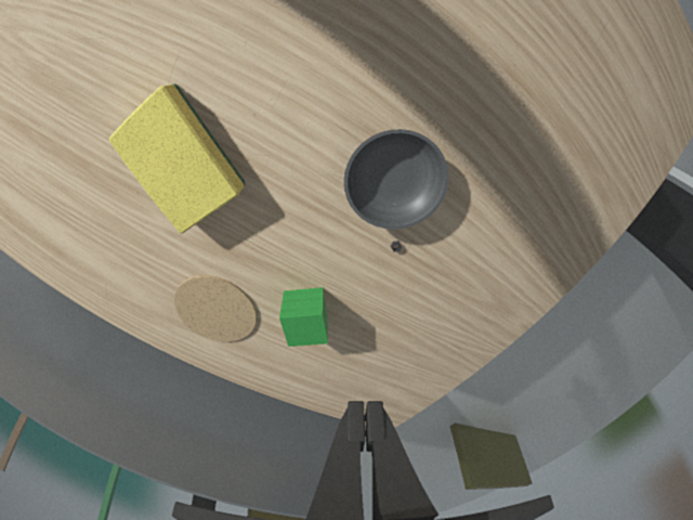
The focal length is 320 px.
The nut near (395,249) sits 31 cm from the camera.
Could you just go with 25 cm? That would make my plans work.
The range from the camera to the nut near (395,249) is 31 cm.
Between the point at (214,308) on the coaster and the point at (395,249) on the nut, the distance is 21 cm.
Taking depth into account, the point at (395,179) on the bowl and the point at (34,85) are 39 cm apart.
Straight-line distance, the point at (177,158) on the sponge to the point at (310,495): 58 cm.
